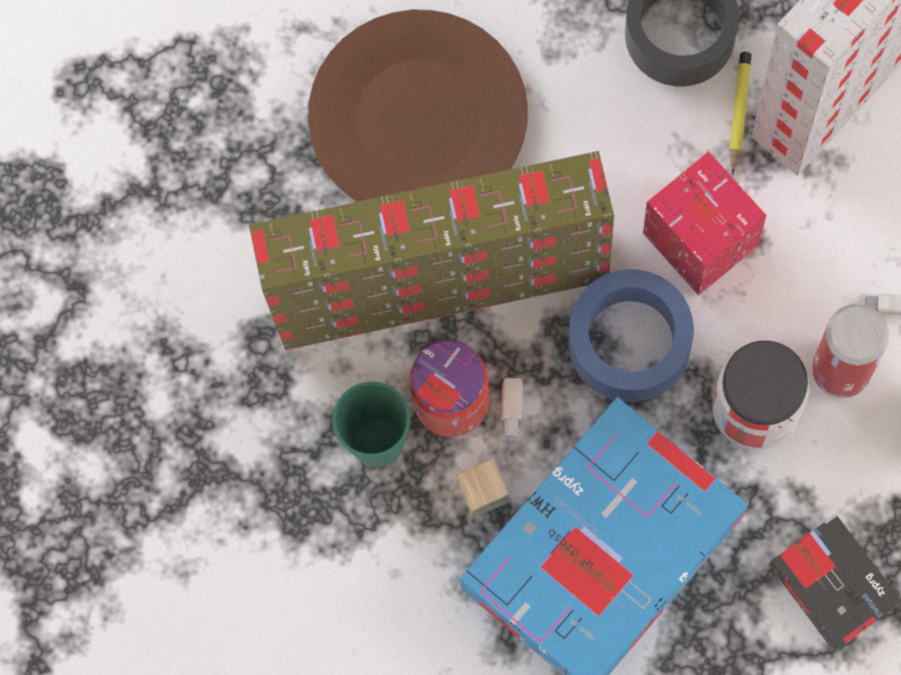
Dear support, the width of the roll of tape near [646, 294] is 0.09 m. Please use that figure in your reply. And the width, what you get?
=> 0.09 m
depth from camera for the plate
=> roughly 2.08 m
